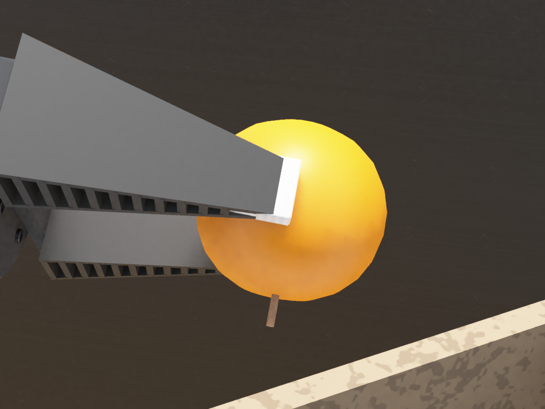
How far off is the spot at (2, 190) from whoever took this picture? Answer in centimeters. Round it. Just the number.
27

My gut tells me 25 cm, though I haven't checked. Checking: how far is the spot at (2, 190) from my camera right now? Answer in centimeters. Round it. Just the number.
27

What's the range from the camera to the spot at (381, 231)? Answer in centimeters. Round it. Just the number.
32

